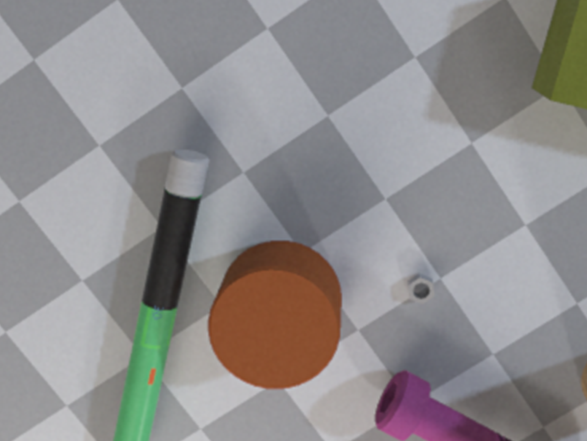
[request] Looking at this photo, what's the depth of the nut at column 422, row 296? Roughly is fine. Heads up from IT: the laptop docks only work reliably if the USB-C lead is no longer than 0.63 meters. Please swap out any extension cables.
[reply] I'd estimate 0.32 meters.
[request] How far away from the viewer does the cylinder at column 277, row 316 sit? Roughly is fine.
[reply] Estimated at 0.3 meters.
